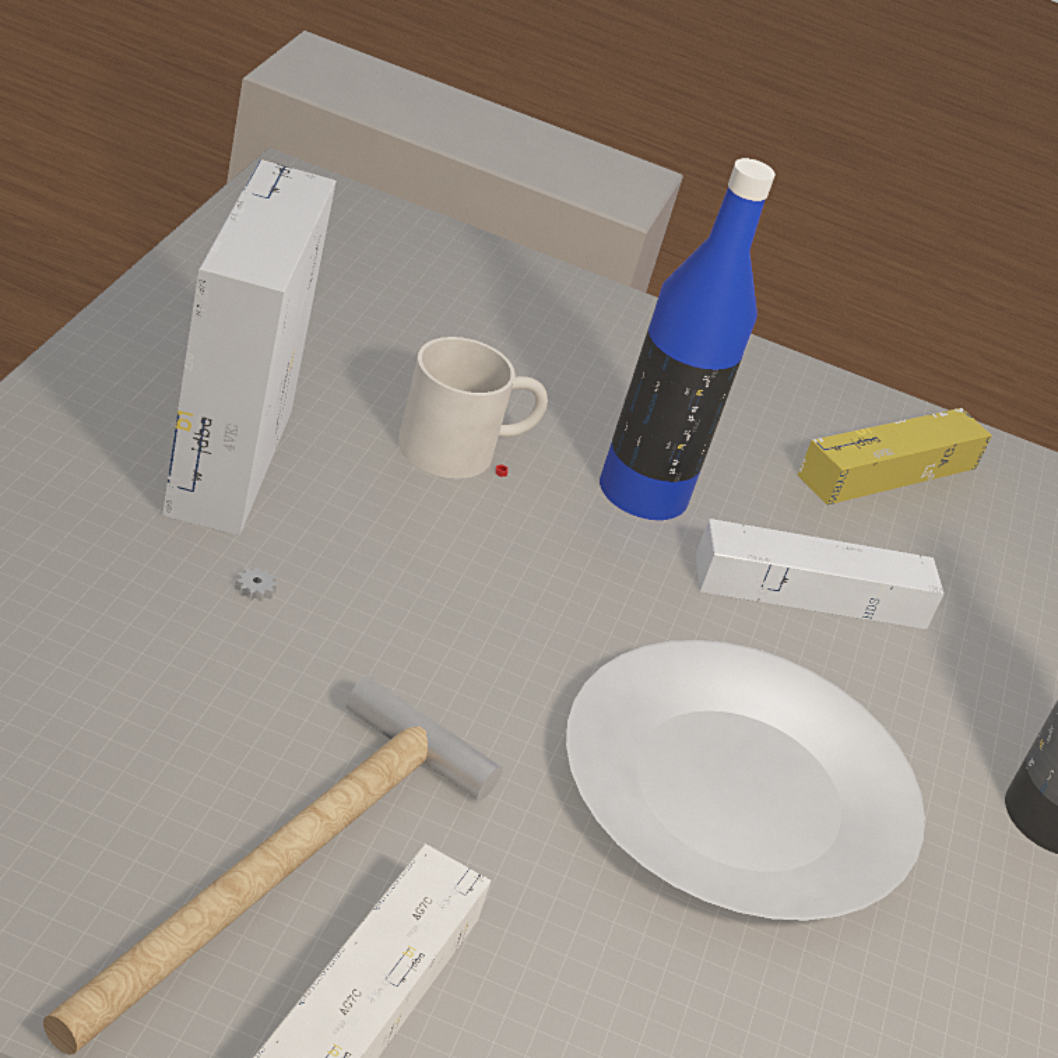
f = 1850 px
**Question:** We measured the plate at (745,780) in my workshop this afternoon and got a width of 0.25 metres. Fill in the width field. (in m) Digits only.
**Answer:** 0.25

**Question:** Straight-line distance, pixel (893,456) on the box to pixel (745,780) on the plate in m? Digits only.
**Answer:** 0.41

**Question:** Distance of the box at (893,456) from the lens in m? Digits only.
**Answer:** 1.57

